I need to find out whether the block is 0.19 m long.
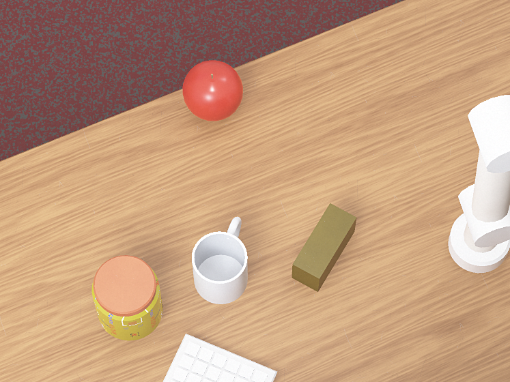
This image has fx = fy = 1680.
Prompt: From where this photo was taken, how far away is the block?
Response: 2.2 m

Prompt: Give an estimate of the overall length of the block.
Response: 0.11 m

